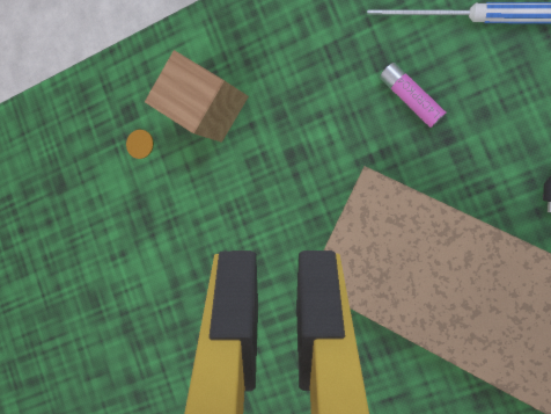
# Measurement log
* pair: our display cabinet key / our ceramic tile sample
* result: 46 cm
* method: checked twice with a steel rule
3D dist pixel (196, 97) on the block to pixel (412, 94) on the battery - 14.4 cm
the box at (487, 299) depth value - 30.8 cm
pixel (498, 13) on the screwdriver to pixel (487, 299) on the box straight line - 18.4 cm
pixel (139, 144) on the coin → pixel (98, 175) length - 4.4 cm
